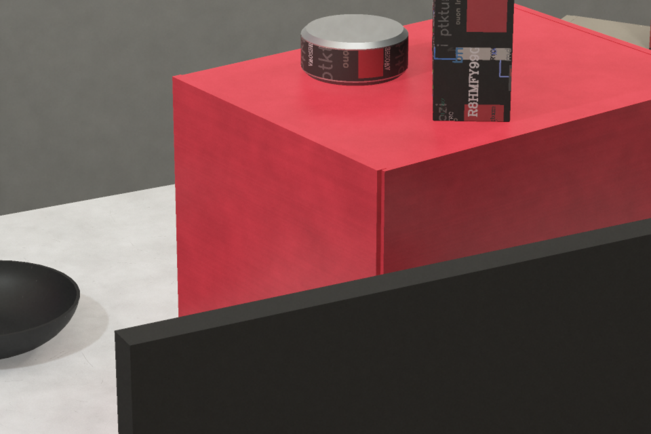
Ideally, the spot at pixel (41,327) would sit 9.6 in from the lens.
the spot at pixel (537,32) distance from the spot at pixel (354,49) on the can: 8.5 in
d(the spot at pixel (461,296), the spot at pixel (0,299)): 32.6 in
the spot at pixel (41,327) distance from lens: 71.4 in
